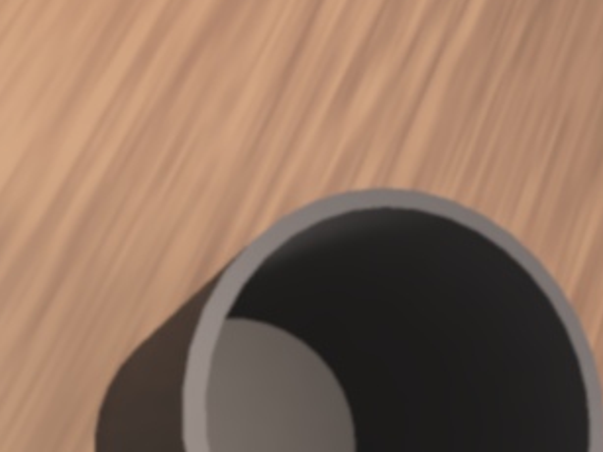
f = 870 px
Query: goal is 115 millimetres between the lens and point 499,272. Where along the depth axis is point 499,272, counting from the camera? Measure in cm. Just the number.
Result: 14.2
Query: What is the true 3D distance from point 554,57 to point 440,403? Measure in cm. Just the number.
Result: 14.7
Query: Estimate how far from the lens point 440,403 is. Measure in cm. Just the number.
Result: 17.6
